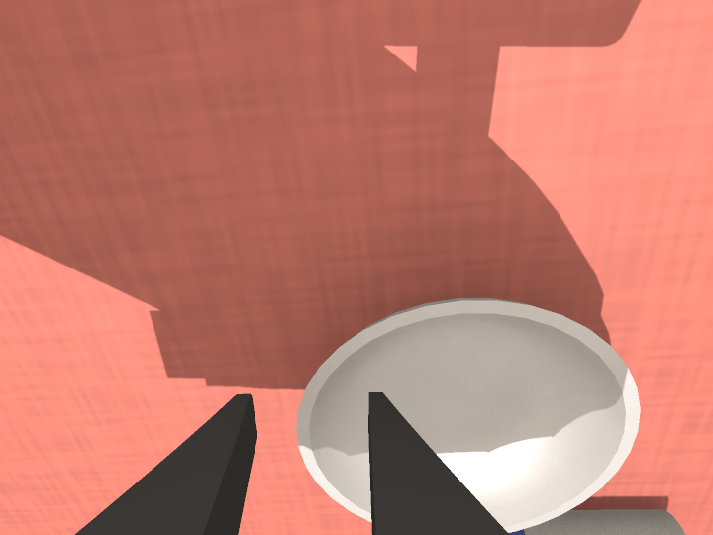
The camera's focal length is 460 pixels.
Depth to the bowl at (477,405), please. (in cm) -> 12 cm
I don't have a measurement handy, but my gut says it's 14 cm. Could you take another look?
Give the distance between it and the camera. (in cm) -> 12 cm
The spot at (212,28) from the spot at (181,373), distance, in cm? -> 9 cm
